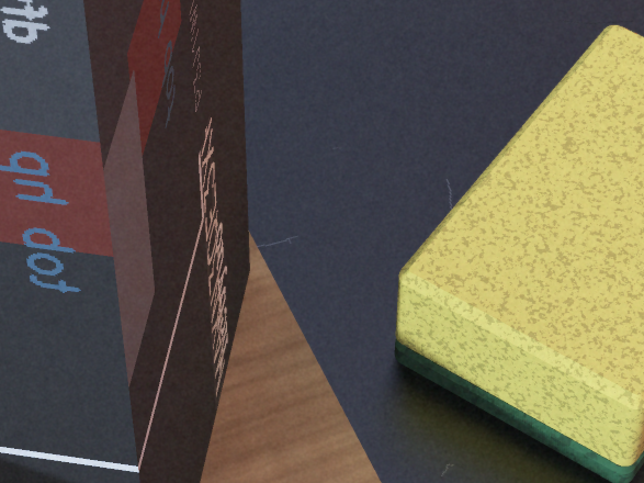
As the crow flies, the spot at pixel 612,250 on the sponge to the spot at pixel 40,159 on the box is 0.17 m.
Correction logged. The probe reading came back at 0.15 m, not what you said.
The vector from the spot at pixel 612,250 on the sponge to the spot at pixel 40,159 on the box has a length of 0.15 m.
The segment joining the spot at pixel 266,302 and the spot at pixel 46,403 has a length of 0.11 m.
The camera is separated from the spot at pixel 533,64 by 0.45 m.
